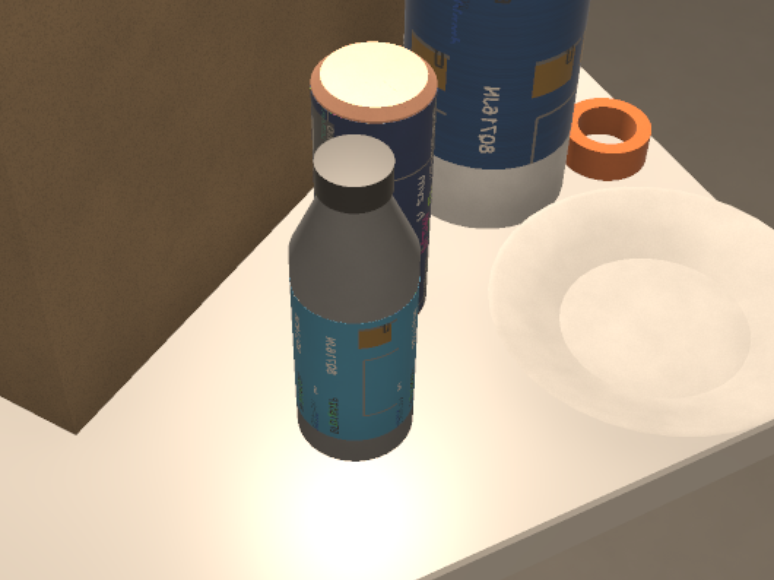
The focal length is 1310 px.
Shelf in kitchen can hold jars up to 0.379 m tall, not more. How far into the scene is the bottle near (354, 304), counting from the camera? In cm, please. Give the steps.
Physical size ≈ 5.0 cm
Edges: (291, 298), (418, 298)
Apparent size = 418 - 291 = 127 px
Distance = focal length × physical size / apparent size = 1310 × 5.0 / 127 = 51.6 cm
